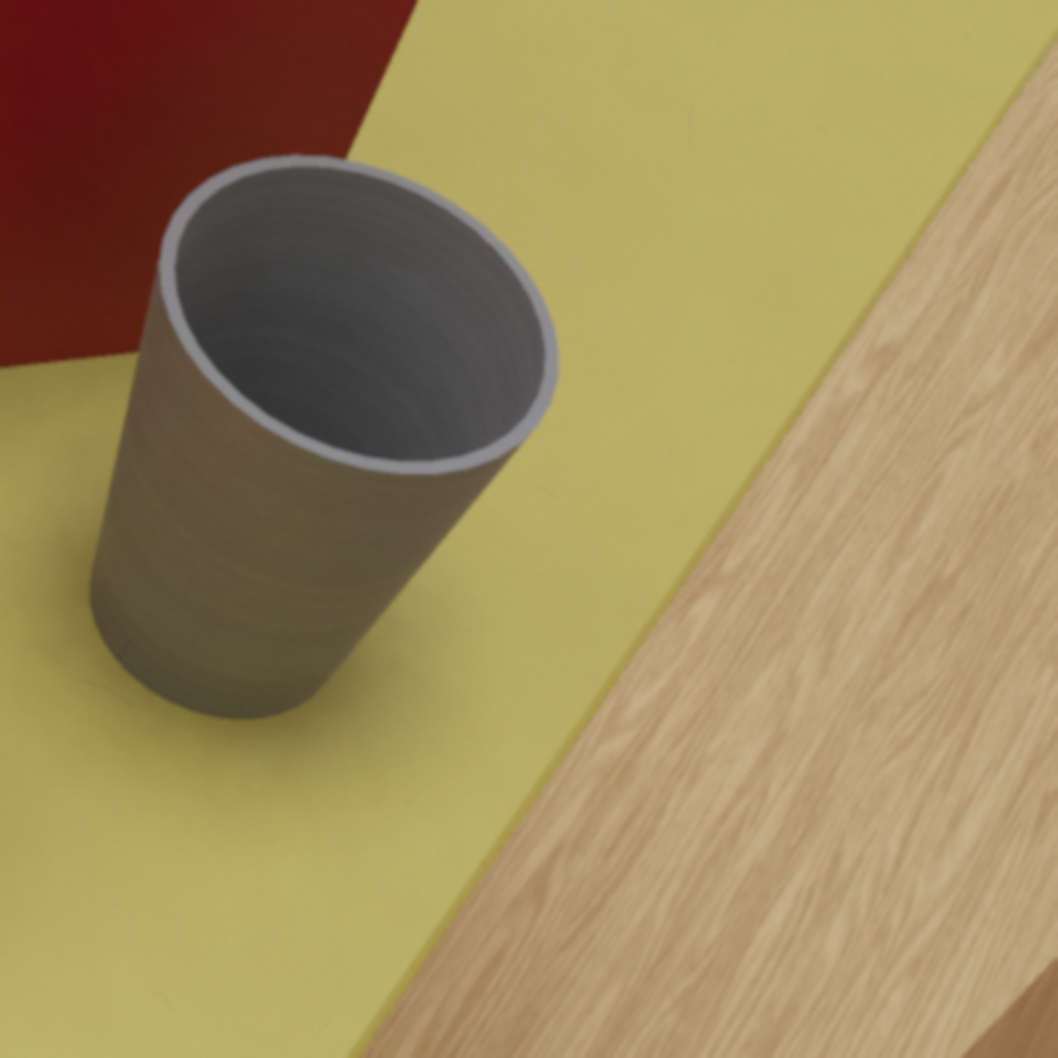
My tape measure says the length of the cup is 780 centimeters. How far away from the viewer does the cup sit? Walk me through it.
780 centimeters can't be right, so I'll go by the picture.
Actual size ≈ 12.2 cm
Opposite edges: (271, 715), (390, 173)
Size in pixels = √((390 - 271)² + (715 - 173)²) = 555 px
Focal length ≈ 3080 px
Distance = focal length · actual size / size in pixels = 3080 · 12.2 / 555 = 67.7 cm
